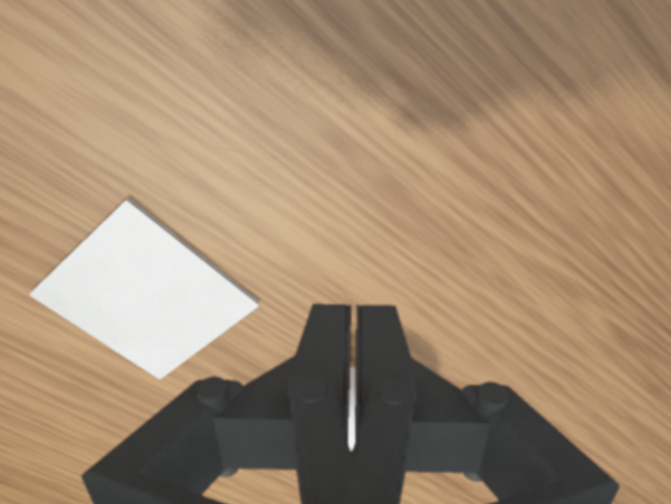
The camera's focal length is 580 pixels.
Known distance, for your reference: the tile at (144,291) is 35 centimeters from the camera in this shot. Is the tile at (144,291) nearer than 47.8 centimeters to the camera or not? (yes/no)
Yes

